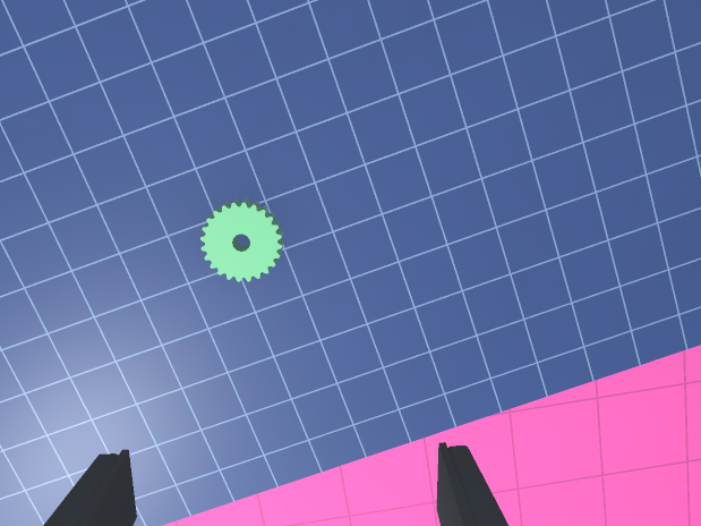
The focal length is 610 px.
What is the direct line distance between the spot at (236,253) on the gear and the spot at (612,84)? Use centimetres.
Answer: 18.8
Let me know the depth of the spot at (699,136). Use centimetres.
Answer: 28.7
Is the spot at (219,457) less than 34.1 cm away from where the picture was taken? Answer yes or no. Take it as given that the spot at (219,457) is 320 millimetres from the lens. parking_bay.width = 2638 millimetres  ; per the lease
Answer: Yes.
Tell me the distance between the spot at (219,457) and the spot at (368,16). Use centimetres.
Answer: 22.9
